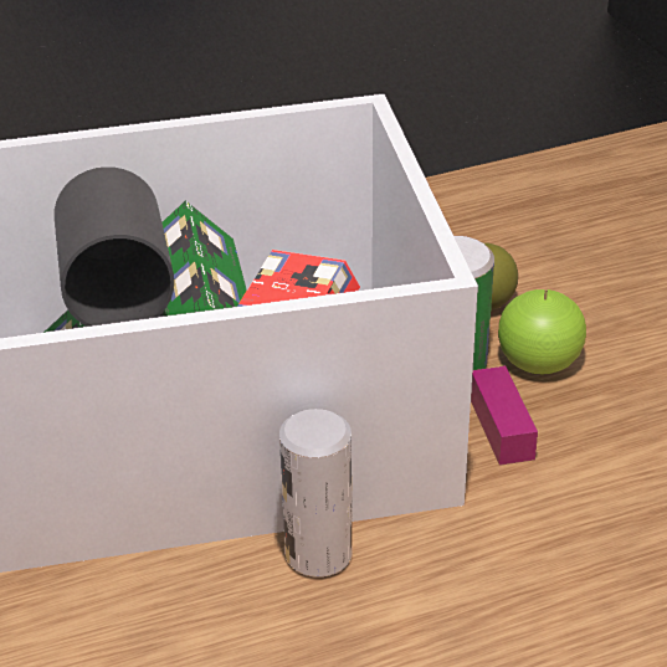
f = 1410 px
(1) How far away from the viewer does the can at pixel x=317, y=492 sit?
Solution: Close to 40.7 inches.
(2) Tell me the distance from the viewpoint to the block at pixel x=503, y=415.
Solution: Close to 47.1 inches.
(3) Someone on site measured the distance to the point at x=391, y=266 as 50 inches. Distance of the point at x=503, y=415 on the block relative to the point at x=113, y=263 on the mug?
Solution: I get 13.9 inches.
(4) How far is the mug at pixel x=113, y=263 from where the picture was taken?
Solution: It's 45.5 inches away.
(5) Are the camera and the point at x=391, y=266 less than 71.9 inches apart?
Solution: yes
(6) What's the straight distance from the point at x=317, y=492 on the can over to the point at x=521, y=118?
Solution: 79.4 inches
